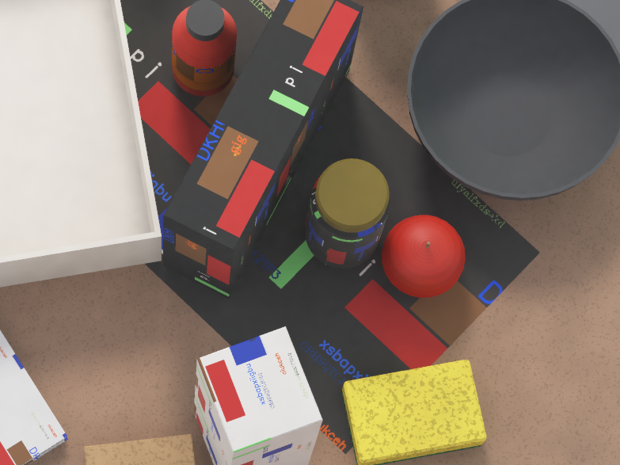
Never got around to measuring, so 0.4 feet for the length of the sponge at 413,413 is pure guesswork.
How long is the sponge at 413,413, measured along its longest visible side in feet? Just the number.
0.3

